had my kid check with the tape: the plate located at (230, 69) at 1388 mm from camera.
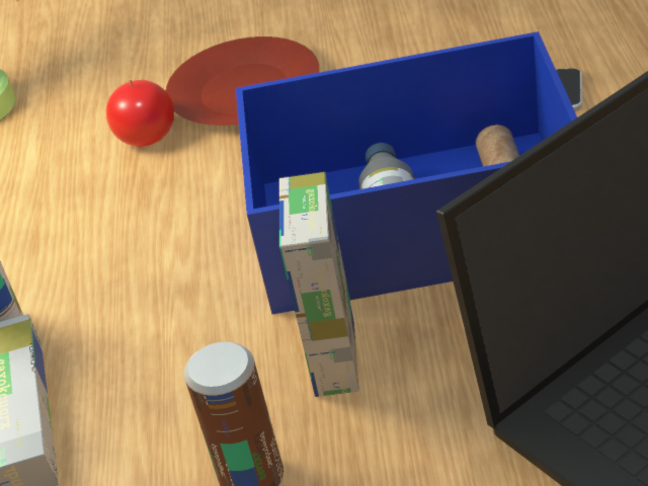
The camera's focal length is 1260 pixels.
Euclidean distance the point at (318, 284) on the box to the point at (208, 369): 110 mm
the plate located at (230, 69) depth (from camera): 1388 mm
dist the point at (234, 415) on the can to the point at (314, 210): 163 mm
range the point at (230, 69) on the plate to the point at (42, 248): 315 mm
